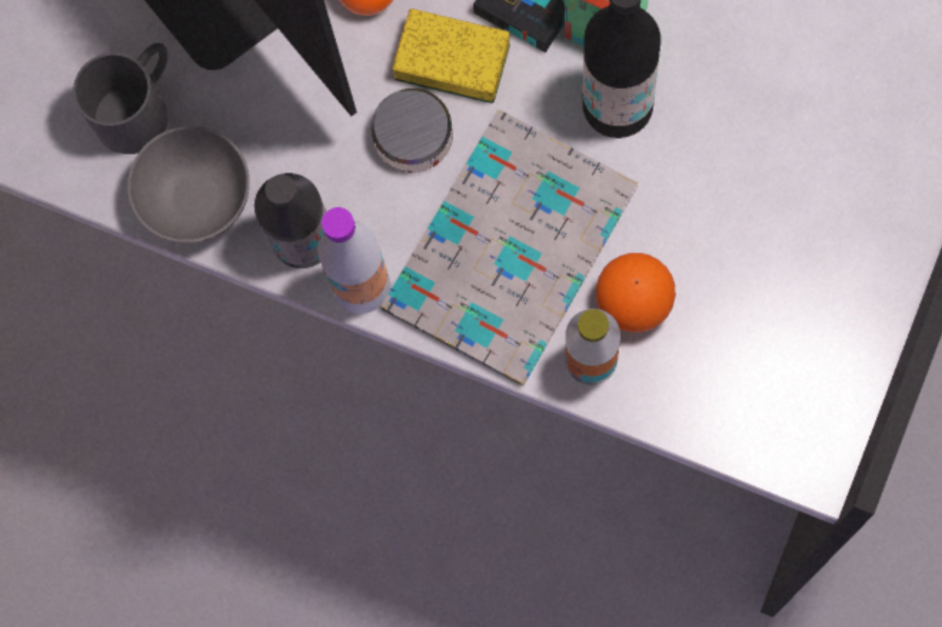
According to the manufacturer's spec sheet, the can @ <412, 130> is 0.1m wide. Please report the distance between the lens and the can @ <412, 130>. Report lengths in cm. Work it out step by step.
Real size ≈ 10.0 cm (from the question)
Endpoints: (372, 130), (452, 130)
Size in pixels = 452 - 372 = 80 px
Focal length ≈ 2030 px
Distance from the camera = focal length * real size / size in pixels = 2030 * 10.0 / 80 = 253.8 cm
